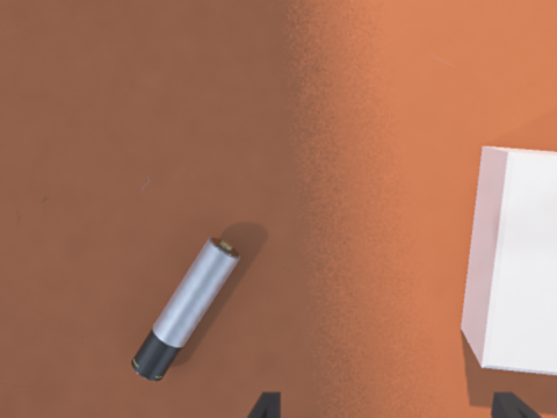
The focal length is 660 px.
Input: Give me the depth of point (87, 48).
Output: Roughly 7.4 inches from the viewpoint.
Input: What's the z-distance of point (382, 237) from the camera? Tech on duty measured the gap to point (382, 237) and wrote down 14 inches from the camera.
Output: 14 inches, going by the figure you gave.
